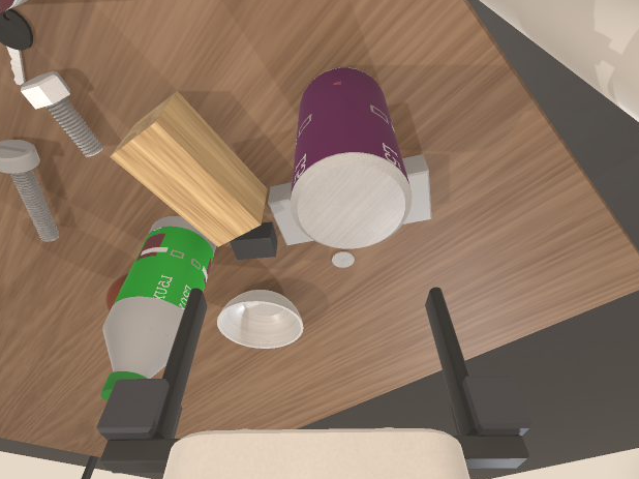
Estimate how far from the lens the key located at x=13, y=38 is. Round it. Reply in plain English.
Approximately 25cm.
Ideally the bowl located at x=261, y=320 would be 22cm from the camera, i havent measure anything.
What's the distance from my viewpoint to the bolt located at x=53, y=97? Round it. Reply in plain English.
It's roughly 26cm from the lens.
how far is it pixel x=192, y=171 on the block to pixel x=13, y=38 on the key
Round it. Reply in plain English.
Around 14cm, point to point.
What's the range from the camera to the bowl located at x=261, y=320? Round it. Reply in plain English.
Looks like 47cm.
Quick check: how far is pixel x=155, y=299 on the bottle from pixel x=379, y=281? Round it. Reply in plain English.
Roughly 24cm in a straight line.
